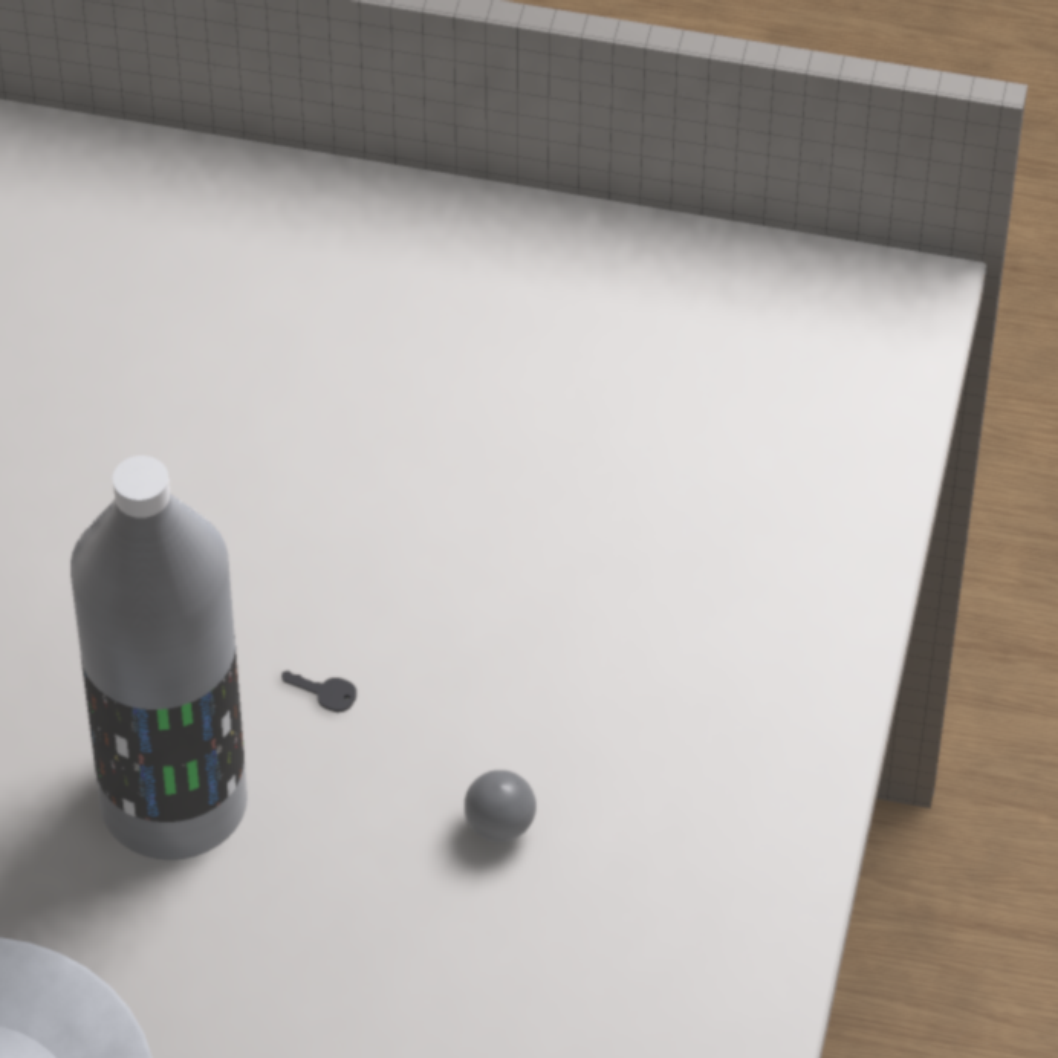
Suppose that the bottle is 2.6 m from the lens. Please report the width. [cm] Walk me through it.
Depth = 260.0 cm (from the question)
Edge pixels: (81, 664), (236, 651)
Span in the image = sqrt((236 - 81)^2 + (664 - 651)^2) = 156 px
Focal length ≈ 4720 px
True span = depth * span in the image / focal length = 260.0 * 156 / 4720 = 8.6 cm
